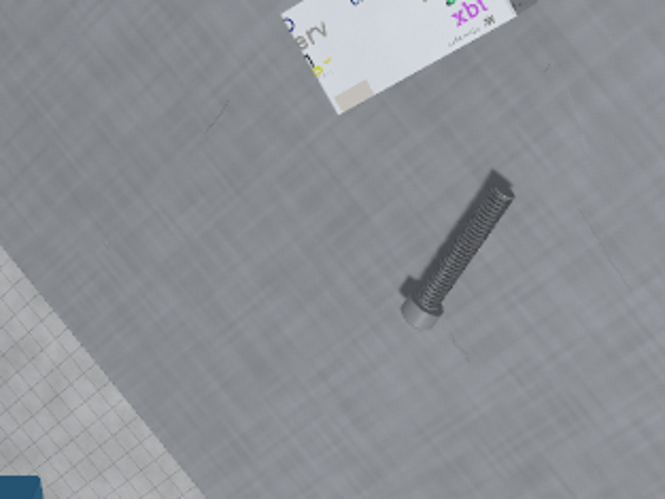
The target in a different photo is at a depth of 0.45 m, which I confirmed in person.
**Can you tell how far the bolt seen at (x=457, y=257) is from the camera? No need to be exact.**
0.37 m

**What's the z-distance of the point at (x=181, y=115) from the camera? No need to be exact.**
0.4 m

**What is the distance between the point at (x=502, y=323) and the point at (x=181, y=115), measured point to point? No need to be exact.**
0.13 m

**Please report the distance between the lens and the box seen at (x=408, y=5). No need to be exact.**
0.33 m

